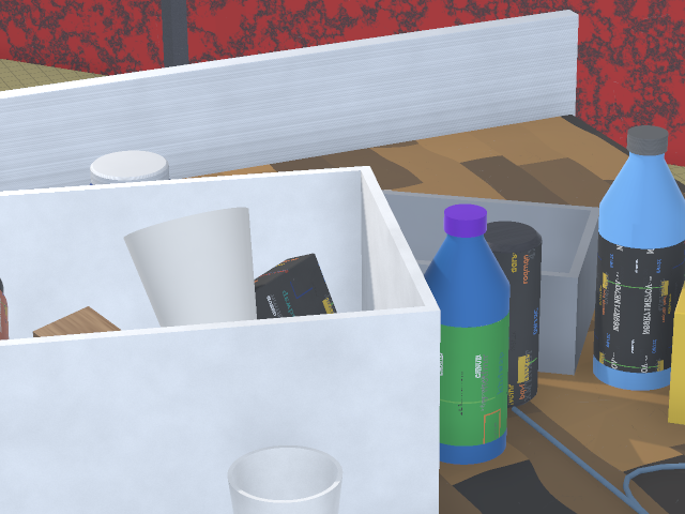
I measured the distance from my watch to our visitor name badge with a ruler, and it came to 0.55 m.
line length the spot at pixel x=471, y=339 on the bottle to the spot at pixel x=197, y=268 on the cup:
0.2 m
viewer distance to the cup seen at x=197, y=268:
1.38 m
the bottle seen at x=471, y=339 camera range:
1.43 m
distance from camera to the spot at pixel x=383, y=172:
2 m
